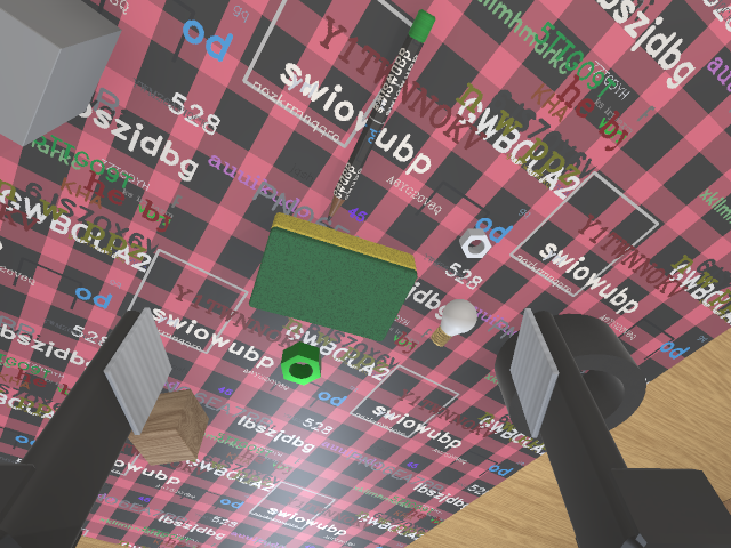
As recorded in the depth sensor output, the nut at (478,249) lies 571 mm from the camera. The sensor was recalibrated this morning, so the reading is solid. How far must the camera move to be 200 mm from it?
371 mm.
